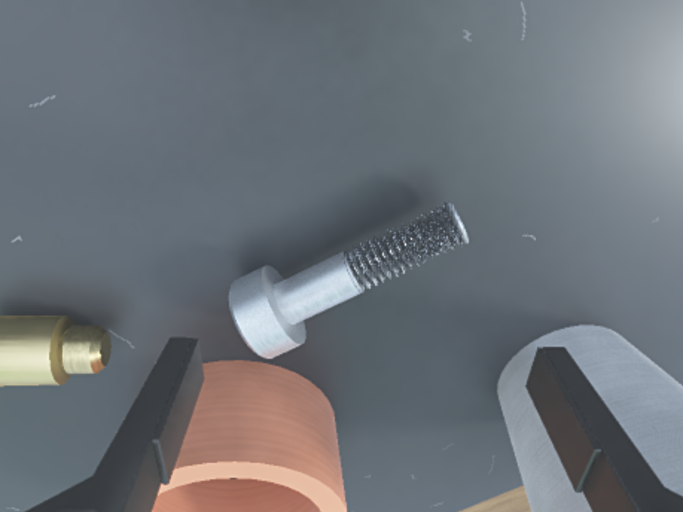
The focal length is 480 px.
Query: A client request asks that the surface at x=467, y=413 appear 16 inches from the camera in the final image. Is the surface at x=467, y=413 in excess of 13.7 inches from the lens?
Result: no
